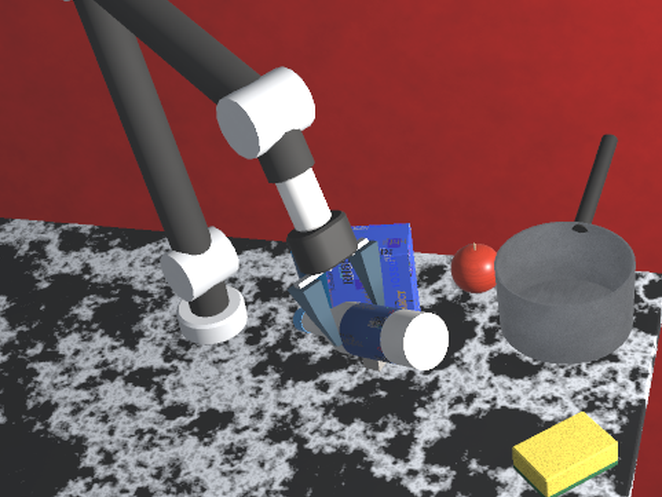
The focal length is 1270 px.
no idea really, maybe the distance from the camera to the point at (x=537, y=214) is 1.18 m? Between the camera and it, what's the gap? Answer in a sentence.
The depth of the point at (x=537, y=214) is 2.09 m.
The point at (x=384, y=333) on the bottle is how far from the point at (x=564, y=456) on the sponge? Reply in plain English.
Straight-line distance, the point at (x=564, y=456) on the sponge to the point at (x=384, y=333) on the bottle: 0.25 m.
